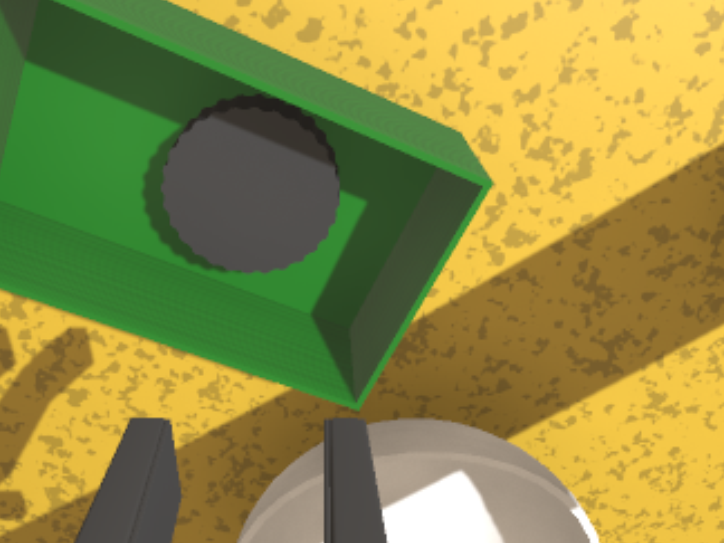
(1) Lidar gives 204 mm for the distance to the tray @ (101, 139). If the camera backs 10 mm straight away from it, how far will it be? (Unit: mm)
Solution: 214
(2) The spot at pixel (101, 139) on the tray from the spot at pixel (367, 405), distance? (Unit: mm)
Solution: 141
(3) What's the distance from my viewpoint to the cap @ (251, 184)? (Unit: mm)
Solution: 198
